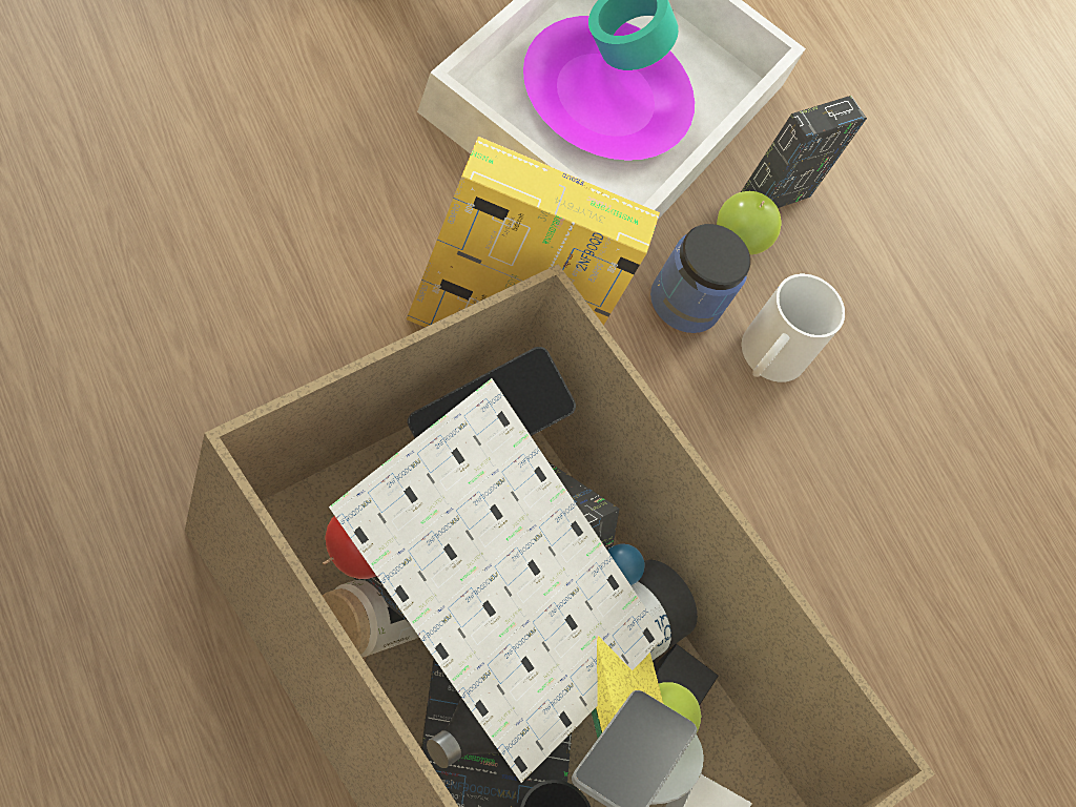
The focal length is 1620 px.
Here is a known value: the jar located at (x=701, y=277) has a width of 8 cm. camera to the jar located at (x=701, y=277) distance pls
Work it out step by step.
Actual size ≈ 8.0 cm (as stated)
Edges: (668, 257), (732, 298)
Size in the image = √((732 - 668)² + (298 - 257)²) = 76 px
Depth = focal length · actual size / size in the image = 1620 · 8.0 / 76 = 170.5 cm
